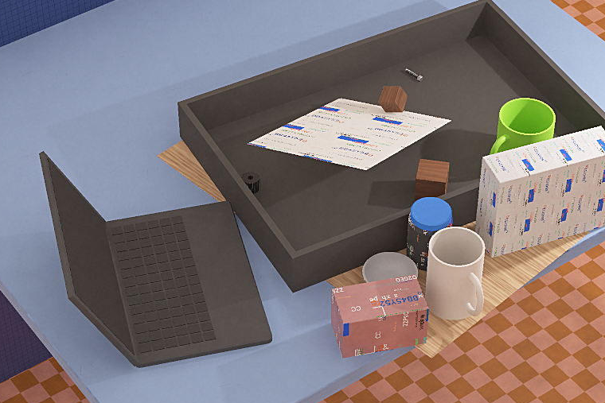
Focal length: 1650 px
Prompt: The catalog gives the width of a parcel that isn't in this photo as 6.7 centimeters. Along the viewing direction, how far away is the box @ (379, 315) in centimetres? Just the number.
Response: 235

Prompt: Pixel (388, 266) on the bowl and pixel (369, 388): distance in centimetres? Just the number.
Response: 96

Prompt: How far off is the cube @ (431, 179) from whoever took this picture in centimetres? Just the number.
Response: 259

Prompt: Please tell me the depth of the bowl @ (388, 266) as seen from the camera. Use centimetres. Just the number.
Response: 252

